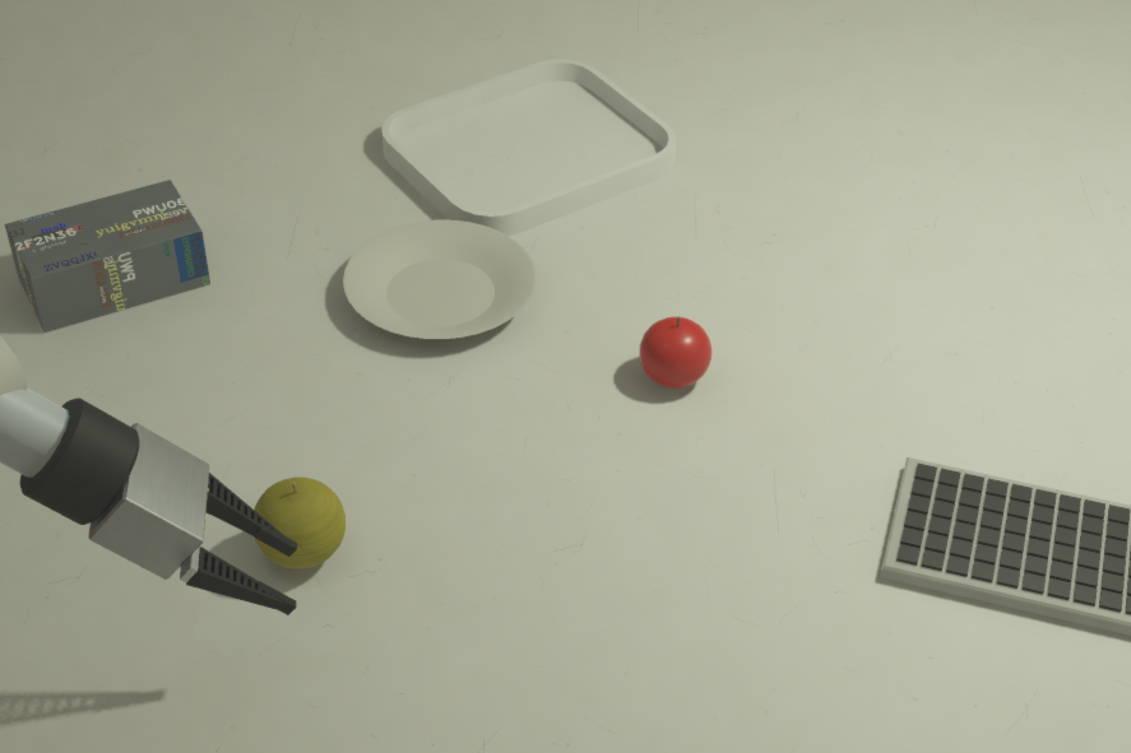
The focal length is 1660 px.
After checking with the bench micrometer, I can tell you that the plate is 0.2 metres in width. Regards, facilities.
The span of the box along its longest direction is 0.2 metres.
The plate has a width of 0.2 metres.
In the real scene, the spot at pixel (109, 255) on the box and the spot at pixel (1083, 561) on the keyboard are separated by 1 metre, point to point.
